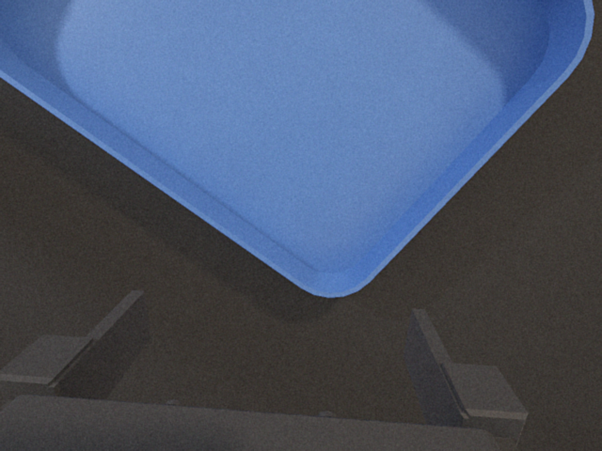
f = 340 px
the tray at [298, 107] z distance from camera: 22 cm
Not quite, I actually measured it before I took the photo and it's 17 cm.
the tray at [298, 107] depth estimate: 17 cm
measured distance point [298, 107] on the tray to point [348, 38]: 4 cm
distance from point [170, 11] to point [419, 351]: 18 cm
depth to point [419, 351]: 9 cm
